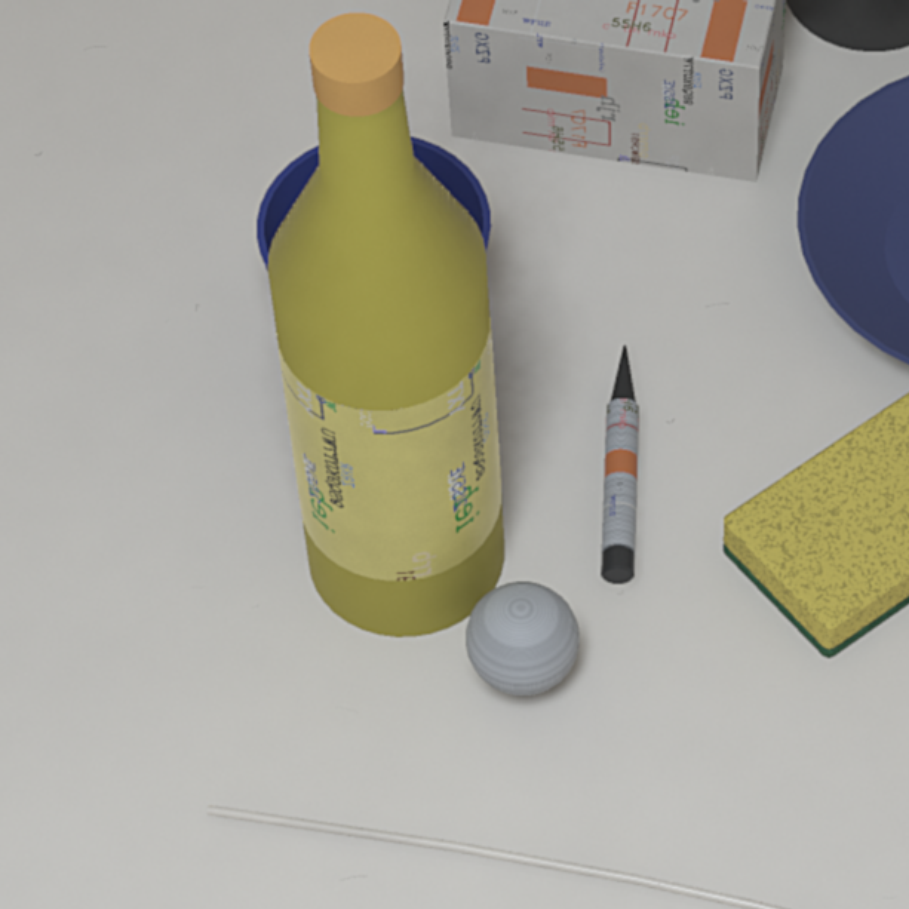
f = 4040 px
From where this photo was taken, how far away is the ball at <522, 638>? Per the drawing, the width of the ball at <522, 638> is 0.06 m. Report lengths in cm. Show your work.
True size = 6.0 cm (from the question)
Edges: (466, 638), (579, 638)
Apparent size = 579 - 466 = 113 px
Distance = focal length * true size / apparent size = 4040 * 6.0 / 113 = 214.5 cm
